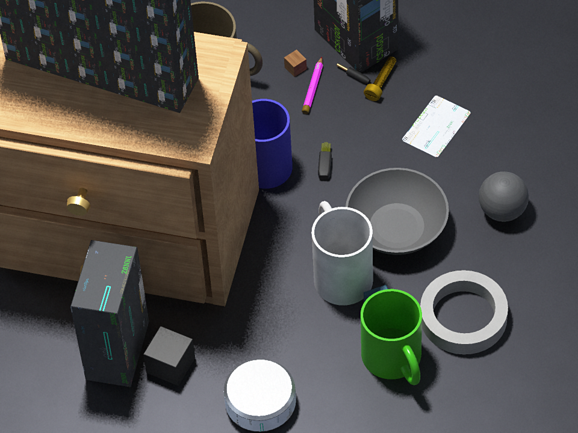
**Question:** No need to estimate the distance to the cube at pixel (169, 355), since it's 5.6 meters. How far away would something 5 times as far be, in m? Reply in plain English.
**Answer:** It works out to 28 meters.

